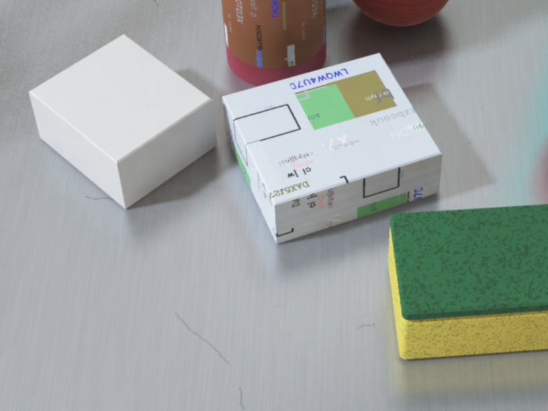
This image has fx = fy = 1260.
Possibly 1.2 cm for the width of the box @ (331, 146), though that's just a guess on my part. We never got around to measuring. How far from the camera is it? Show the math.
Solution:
Physical size ≈ 9.0 cm
Edge pixels: (243, 172), (418, 116)
Size in the image = √((418 − 243)² + (172 − 116)²) = 184 px
Distance from the camera = focal length × physical size / size in the image = 1260 × 9.0 / 184 = 61.6 cm
